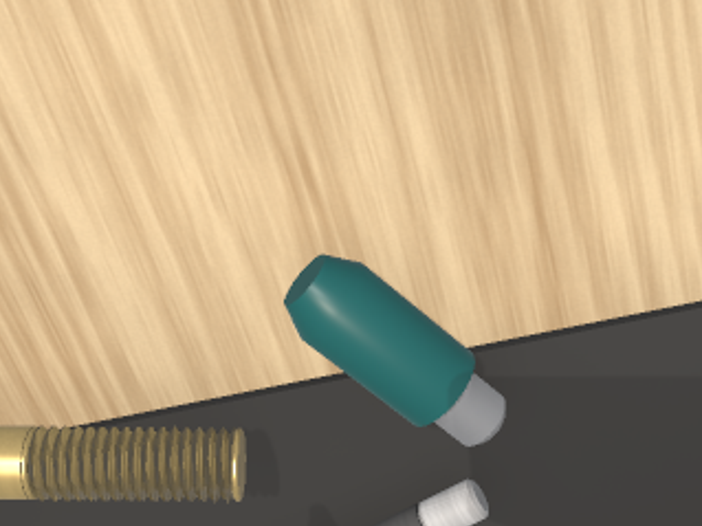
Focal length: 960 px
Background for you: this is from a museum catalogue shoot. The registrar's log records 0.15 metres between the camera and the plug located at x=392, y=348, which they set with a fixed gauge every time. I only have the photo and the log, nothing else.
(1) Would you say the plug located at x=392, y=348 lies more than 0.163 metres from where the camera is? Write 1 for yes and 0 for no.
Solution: 0
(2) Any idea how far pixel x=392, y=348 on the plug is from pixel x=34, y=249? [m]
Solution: 0.063
